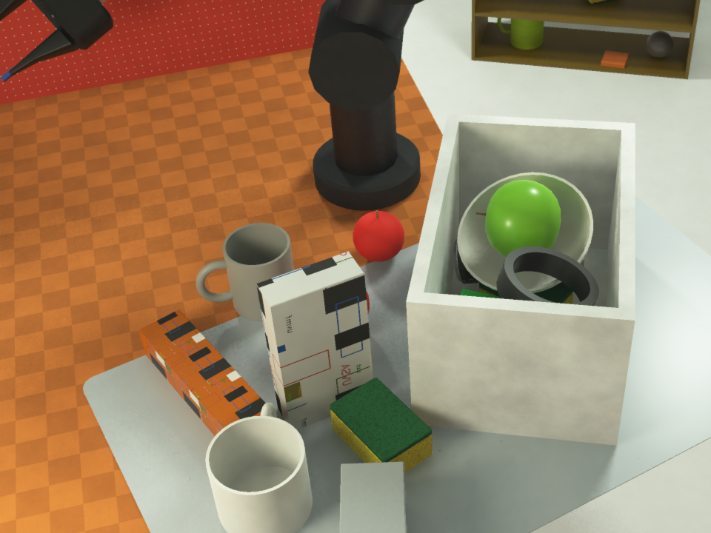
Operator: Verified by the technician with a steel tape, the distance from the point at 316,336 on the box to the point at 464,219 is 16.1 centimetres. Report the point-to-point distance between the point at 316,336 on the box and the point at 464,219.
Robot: 16.1 centimetres.
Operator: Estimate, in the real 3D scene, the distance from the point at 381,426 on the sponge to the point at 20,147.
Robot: 53.3 centimetres.
